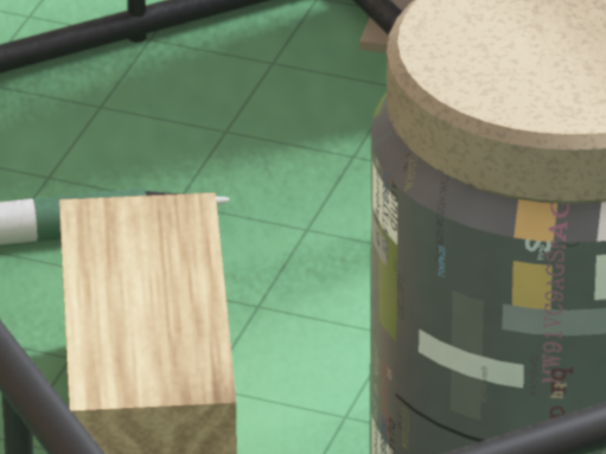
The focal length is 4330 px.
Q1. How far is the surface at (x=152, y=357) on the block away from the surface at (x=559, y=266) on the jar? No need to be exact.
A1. 10 cm

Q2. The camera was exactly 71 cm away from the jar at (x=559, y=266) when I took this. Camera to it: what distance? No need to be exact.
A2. 71 cm

